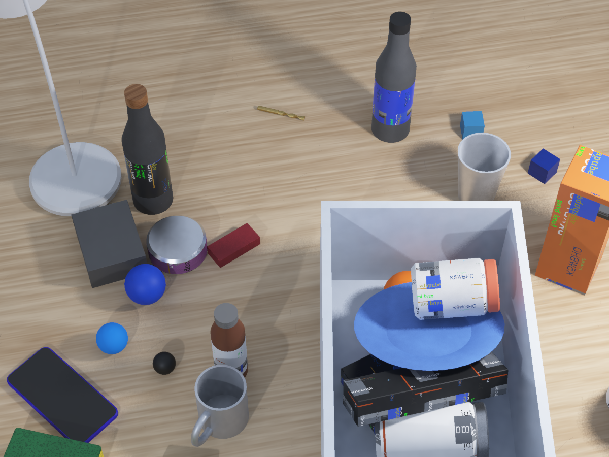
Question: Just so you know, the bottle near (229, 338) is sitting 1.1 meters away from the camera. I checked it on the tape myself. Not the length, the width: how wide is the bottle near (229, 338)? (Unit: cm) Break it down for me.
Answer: Distance ≈ 110.0 cm (your figure)
Edge pixels: (211, 342), (245, 339)
Apparent span = √((245 − 211)² + (342 − 339)²) = 34 px
Focal length ≈ 1170 px
True span = distance × apparent span / focal length = 110.0 × 34 / 1170 = 3.2 cm
